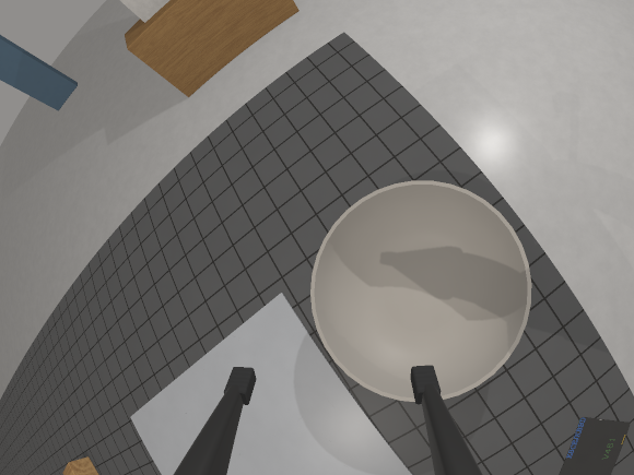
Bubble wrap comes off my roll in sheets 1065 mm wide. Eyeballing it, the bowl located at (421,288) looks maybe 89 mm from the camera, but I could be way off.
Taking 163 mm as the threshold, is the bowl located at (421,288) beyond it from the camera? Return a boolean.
True
